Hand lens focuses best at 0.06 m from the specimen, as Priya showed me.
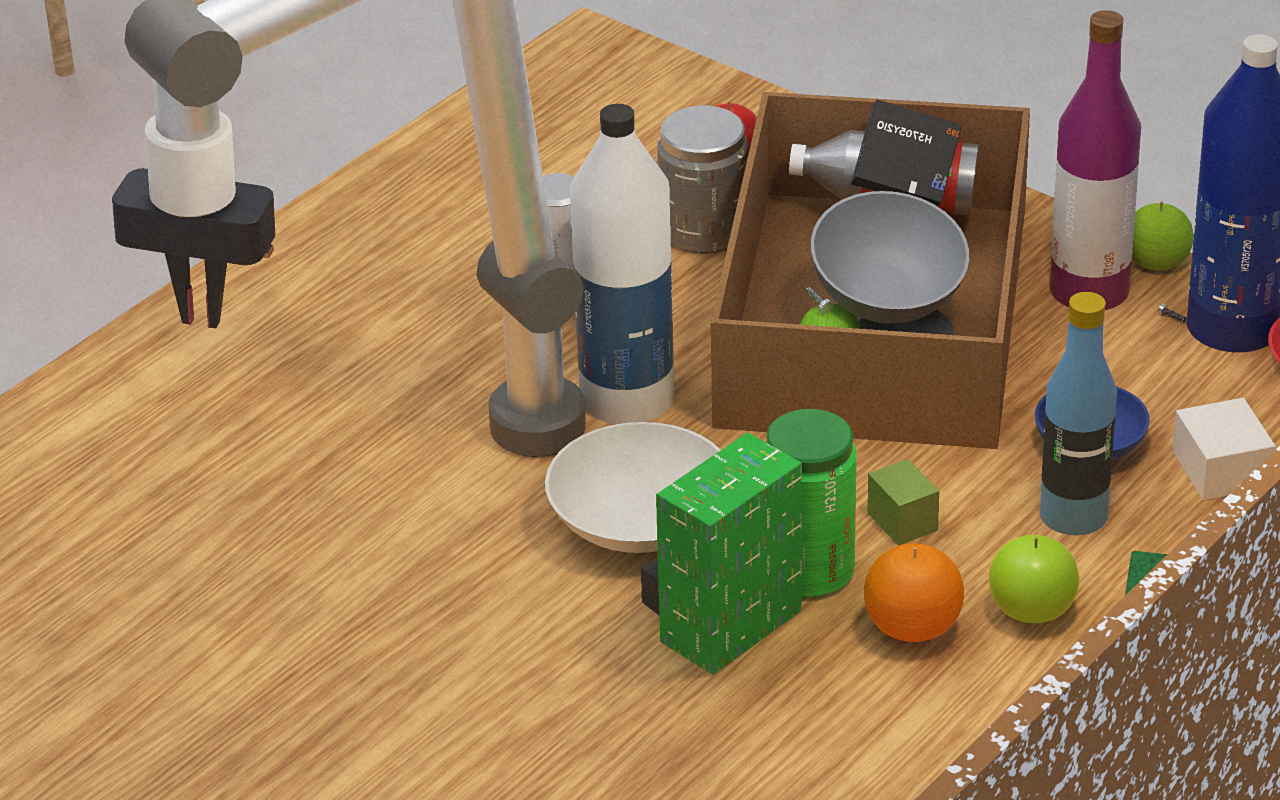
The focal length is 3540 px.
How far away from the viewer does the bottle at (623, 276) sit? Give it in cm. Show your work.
Physical size ~ 8.6 cm
Endpoints: (573, 265), (670, 261)
Apparent size = sqrt((670 - 573)**2 + (265 - 261)**2) = 97 px
Depth = focal length * physical size / apparent size = 3540 * 8.6 / 97 = 313.9 cm
